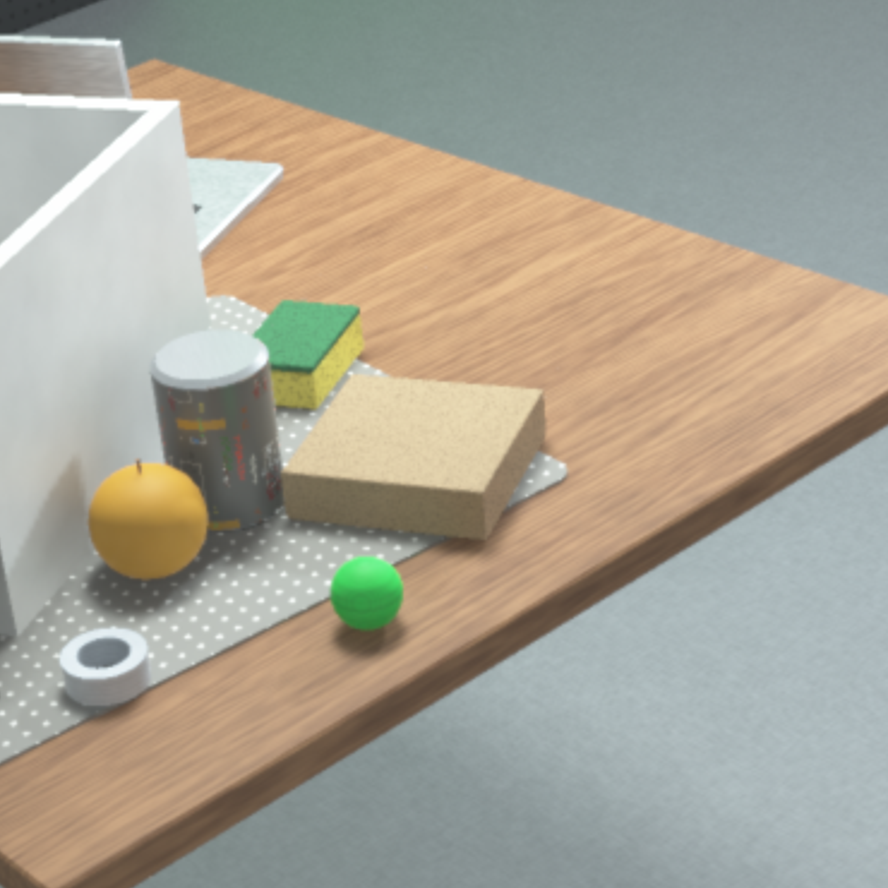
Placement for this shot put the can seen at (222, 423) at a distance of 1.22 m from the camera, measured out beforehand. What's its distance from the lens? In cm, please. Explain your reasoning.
Distance from the camera = 122.0 cm (from the question)
So the depth is 122.0 cm.
